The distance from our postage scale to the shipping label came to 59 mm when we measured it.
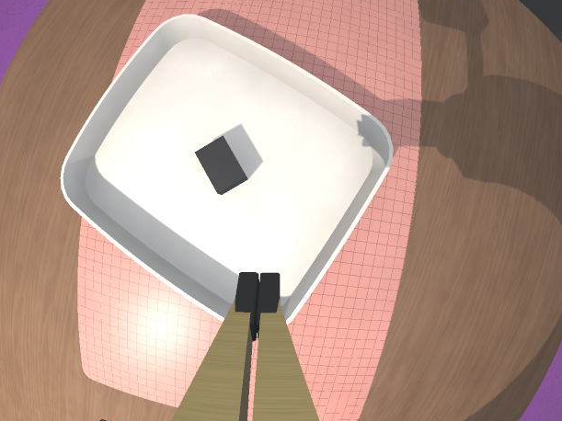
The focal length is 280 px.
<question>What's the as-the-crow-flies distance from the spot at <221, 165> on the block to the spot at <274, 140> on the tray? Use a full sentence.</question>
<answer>Going straight from the spot at <221, 165> on the block to the spot at <274, 140> on the tray covers 61 mm.</answer>
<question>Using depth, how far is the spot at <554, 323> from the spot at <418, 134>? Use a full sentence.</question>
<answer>From the spot at <554, 323> to the spot at <418, 134> it is 434 mm.</answer>
